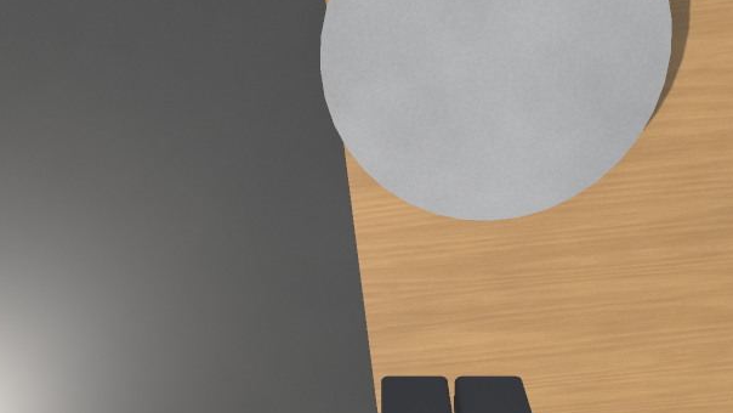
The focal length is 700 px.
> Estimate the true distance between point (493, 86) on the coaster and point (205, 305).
102 mm.
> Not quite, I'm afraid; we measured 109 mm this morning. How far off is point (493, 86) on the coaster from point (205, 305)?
109 mm.
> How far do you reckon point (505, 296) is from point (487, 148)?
50 mm.
